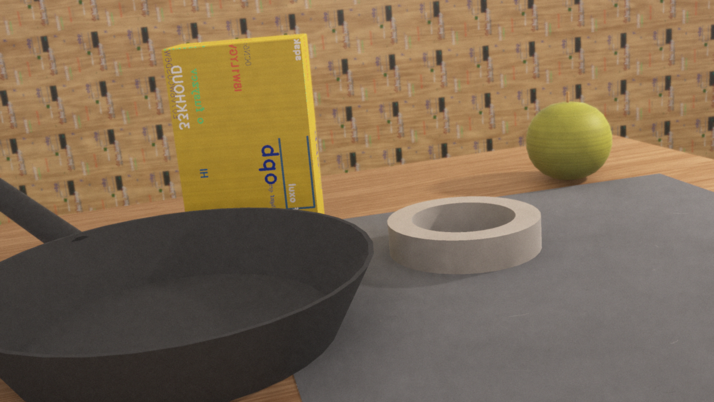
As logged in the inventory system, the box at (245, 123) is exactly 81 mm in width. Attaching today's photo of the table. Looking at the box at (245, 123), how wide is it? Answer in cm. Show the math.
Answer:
True size = 8.1 cm, as given
So the width is 8.1 cm.
